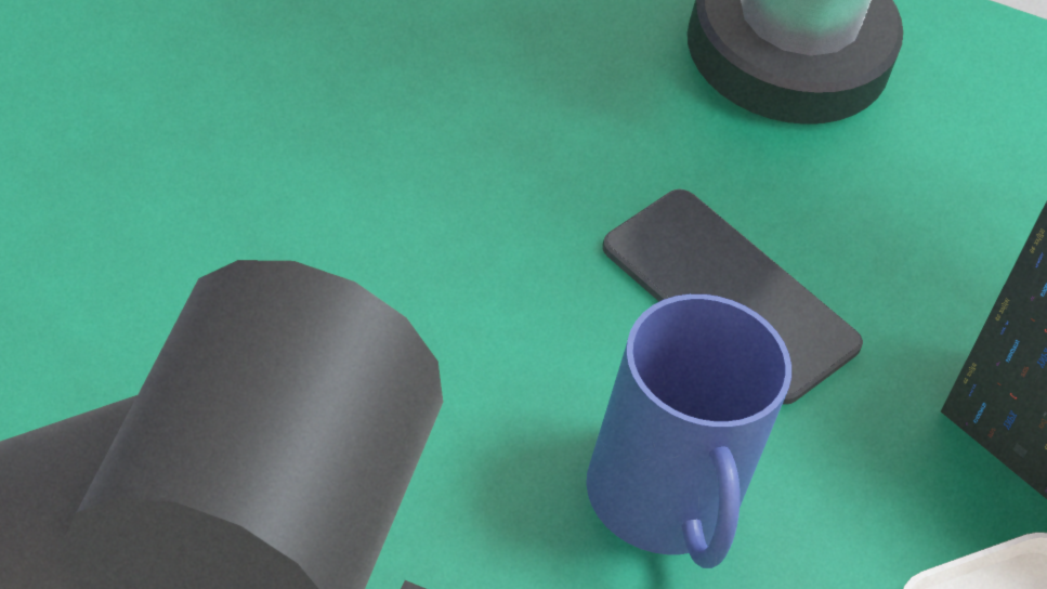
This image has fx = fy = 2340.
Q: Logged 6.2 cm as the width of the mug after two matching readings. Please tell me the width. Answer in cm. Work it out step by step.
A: Physical size = 6.2 cm, as given
Answer: 6.2 cm
